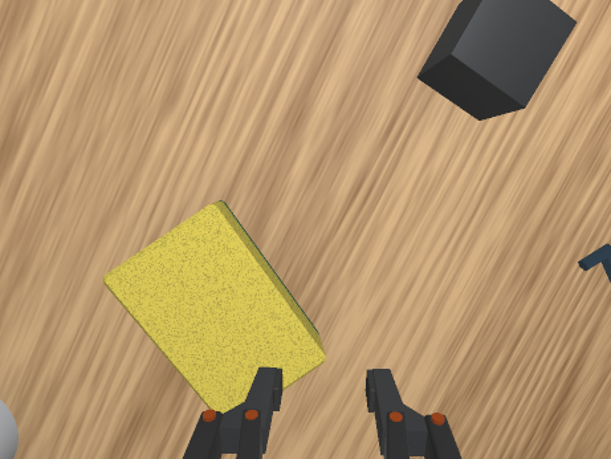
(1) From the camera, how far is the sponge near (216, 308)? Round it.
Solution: 9 in
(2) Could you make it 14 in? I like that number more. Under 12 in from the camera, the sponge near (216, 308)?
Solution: yes
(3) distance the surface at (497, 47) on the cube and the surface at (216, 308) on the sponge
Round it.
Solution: 8 in
